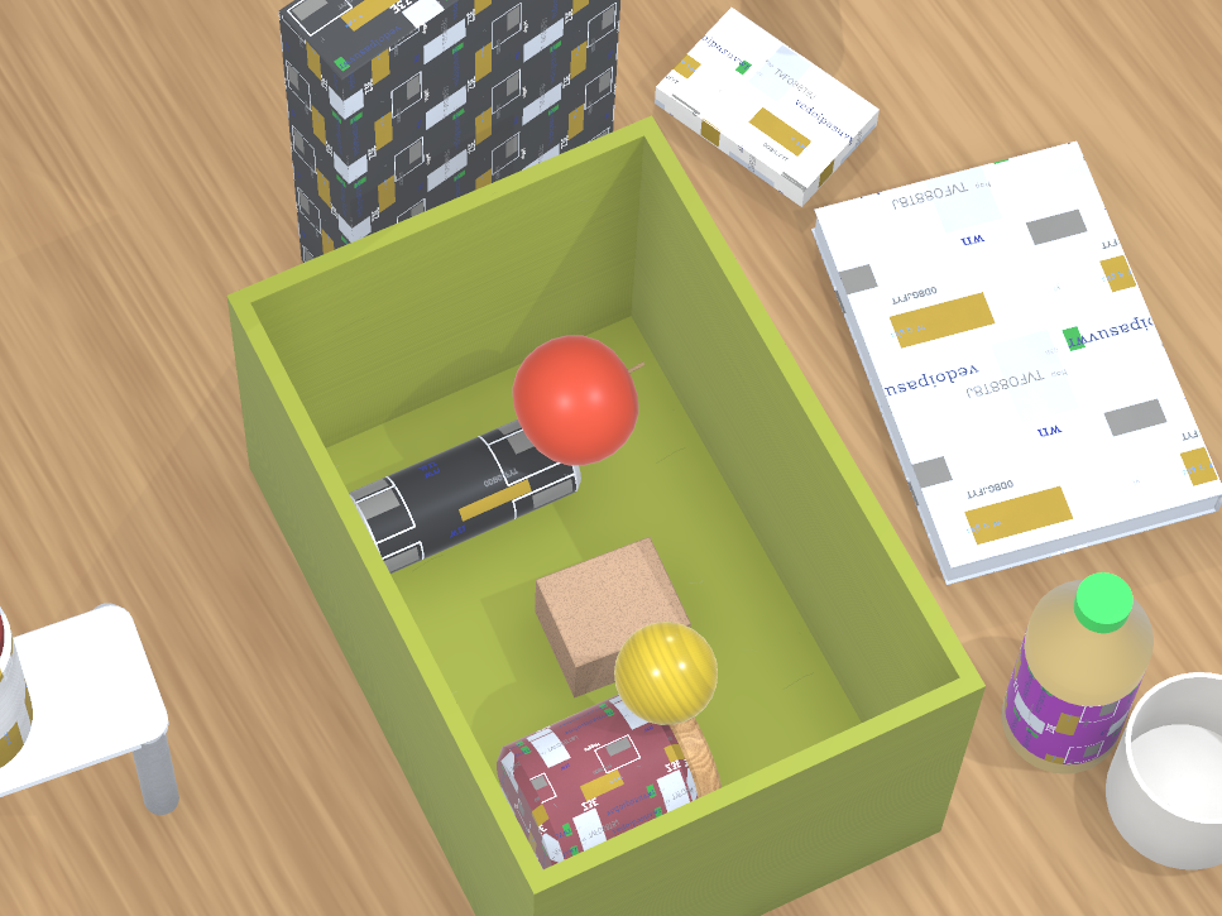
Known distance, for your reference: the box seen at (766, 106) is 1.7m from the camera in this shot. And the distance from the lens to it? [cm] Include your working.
Distance = 170.0 cm, as given
Answer: 170.0 cm
